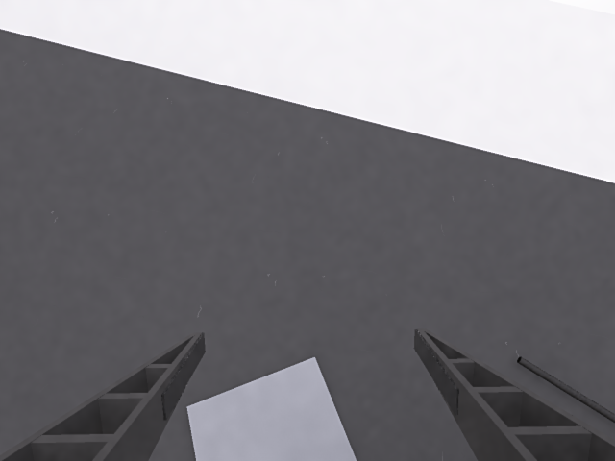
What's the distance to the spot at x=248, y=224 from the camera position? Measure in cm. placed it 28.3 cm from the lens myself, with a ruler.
28.3

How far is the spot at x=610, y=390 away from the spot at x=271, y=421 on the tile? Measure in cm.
23.7

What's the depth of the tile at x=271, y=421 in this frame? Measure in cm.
19.3

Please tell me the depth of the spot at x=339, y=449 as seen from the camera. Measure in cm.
18.8

